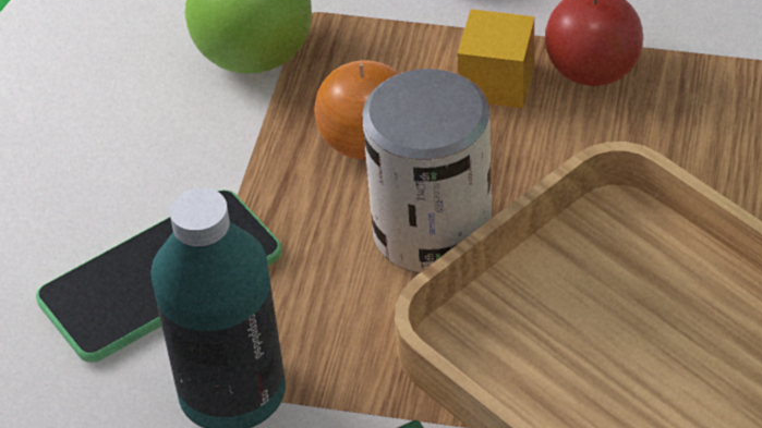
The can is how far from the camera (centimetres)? 114.1cm.
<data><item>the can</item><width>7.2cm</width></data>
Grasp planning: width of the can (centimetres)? 7.2cm.
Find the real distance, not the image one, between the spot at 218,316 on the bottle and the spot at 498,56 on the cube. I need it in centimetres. 31cm.
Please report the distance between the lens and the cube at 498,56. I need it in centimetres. 128.6cm.
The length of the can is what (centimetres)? 11.8cm.
